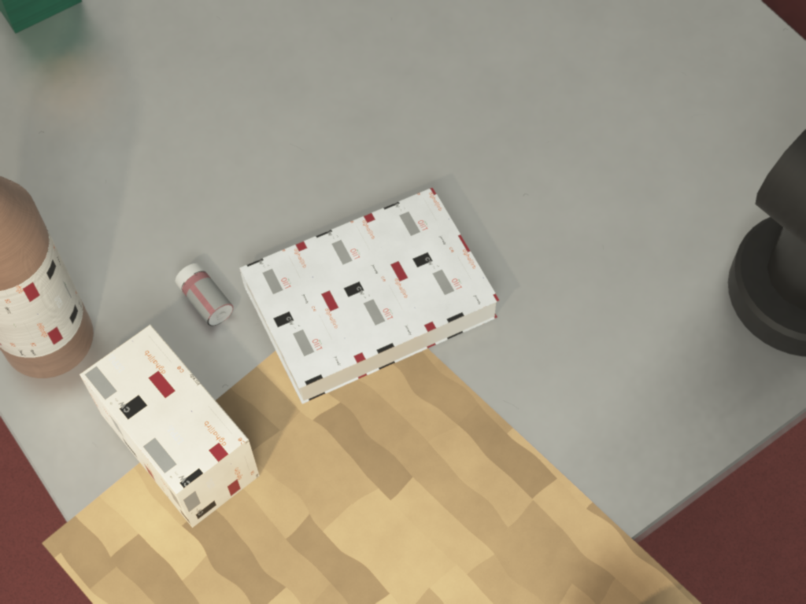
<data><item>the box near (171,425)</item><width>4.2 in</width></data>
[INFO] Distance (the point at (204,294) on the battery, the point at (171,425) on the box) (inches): 8.2
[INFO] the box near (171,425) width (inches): 4.2
